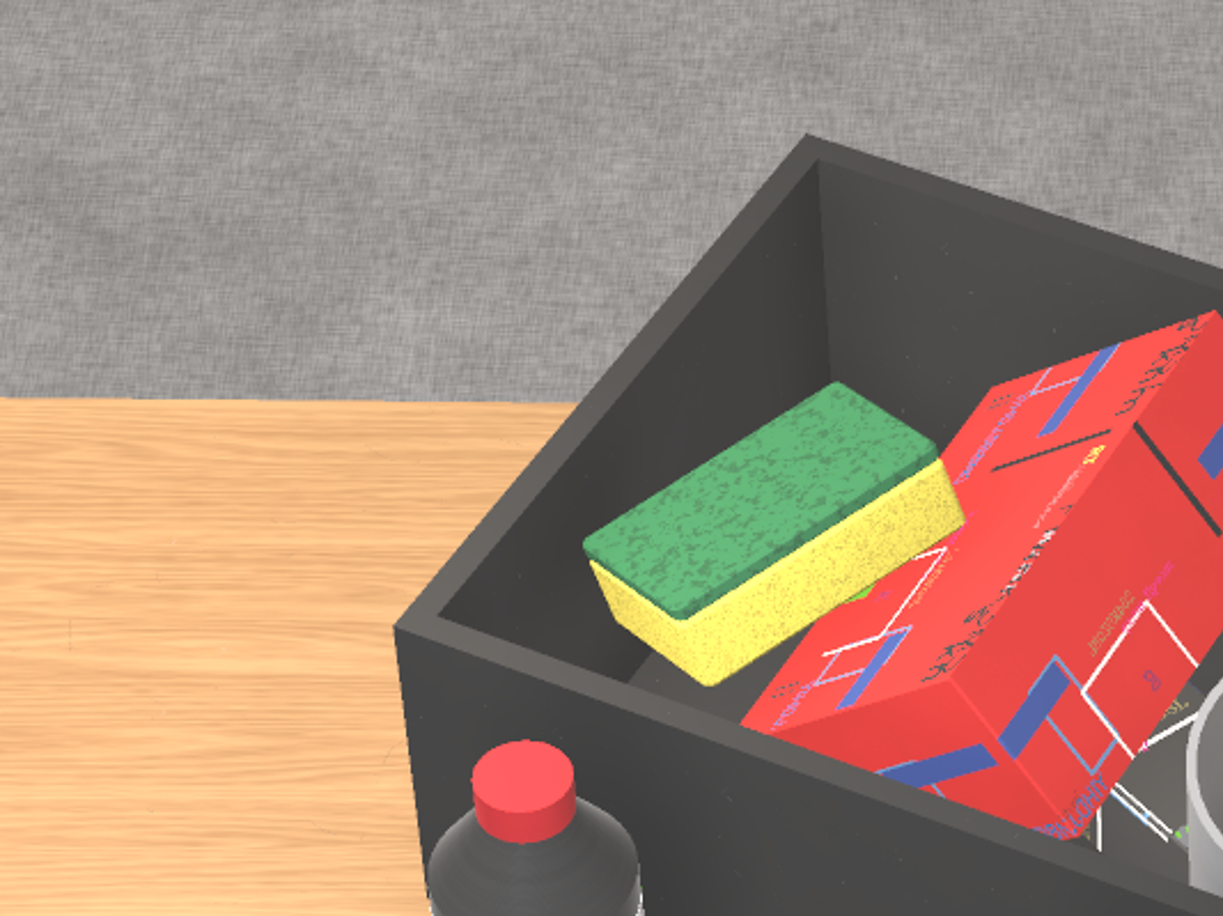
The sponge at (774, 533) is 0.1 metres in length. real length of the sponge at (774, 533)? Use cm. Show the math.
True span ~ 10.0 cm (from the question)
So the length is 10.0 cm.
